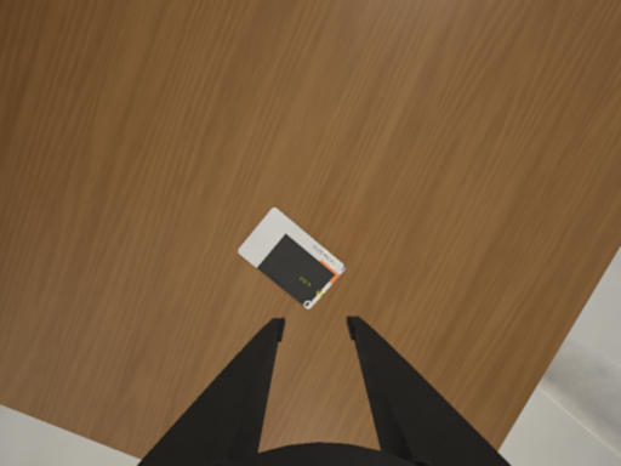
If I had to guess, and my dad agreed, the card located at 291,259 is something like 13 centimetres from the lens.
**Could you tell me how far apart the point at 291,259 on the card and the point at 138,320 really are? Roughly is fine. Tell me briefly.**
My estimate is 16 centimetres.

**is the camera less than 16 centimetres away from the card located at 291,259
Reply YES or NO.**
NO

